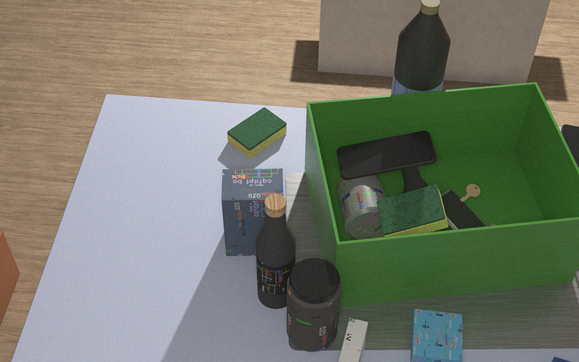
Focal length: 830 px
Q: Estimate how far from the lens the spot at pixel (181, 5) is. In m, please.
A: 3.35 meters.
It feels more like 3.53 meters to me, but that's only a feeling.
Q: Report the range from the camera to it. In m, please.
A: 3.35 meters.
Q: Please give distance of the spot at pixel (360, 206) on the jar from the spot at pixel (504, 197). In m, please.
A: 0.31 meters.
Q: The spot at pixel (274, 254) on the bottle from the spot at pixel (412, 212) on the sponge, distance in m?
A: 0.22 meters.
